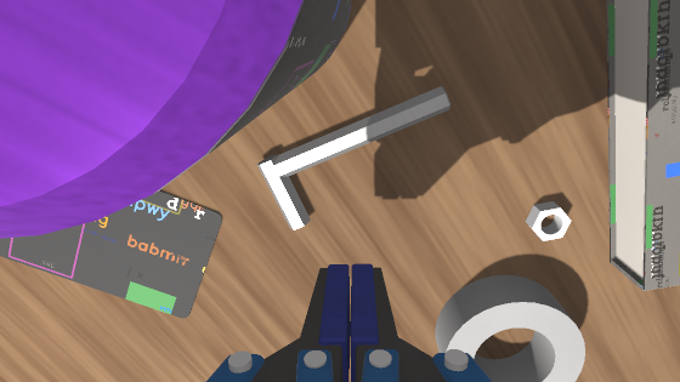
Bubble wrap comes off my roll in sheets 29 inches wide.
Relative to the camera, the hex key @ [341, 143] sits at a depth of 5.8 inches.
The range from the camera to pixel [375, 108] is 5.9 inches.
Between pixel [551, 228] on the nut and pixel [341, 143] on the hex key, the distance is 3.5 inches.
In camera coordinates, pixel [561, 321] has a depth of 6.1 inches.
